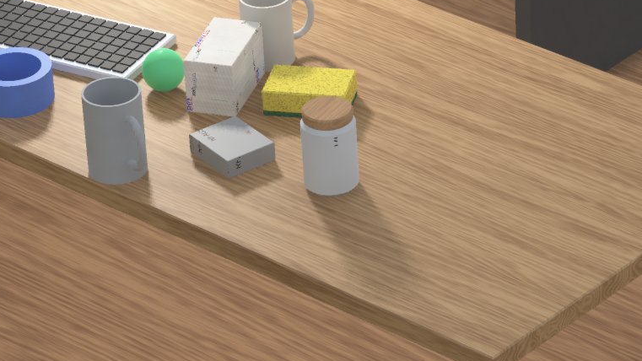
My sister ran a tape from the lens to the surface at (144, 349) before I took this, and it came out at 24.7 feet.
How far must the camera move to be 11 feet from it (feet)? That would be 13.7 feet.
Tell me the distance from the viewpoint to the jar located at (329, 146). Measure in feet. That's 19 feet.
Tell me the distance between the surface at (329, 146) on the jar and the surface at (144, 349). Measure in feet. I get 5.9 feet.
